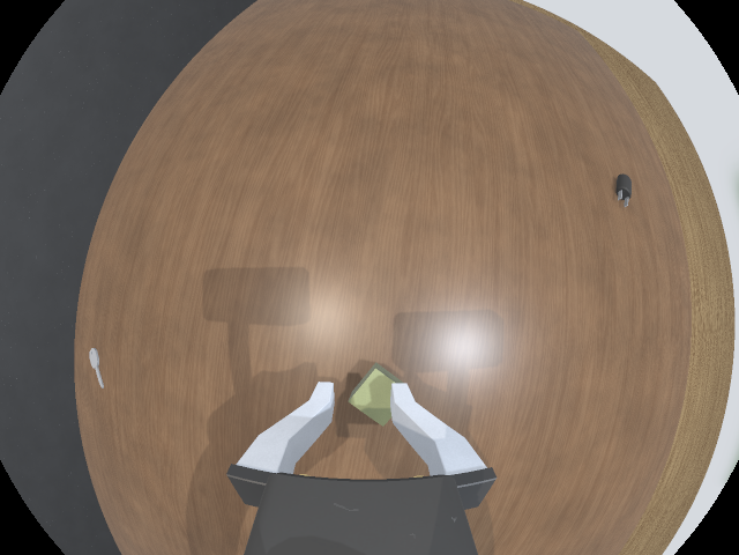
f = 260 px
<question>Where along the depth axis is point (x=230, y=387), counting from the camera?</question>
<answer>Looks like 171 millimetres.</answer>
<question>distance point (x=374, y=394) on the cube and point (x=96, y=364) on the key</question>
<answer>It comes to 342 millimetres.</answer>
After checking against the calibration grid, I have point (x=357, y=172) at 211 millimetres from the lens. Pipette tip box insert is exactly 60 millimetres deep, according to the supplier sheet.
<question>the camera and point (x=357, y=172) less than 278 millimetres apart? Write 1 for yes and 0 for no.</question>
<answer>1</answer>
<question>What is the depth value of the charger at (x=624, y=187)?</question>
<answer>186 millimetres from the camera.</answer>
